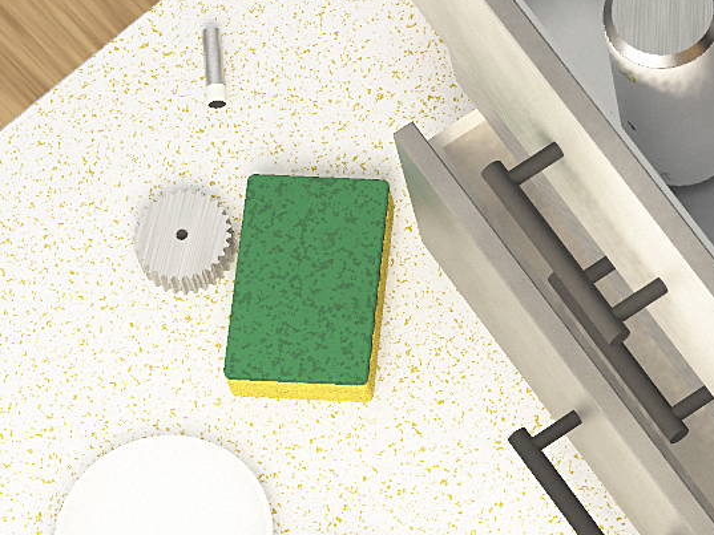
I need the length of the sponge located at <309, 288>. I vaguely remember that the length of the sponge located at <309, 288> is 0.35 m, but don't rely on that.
0.12 m
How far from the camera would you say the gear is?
2.62 m
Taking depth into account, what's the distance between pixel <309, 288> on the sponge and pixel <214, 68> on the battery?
0.15 m
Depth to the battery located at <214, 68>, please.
2.68 m
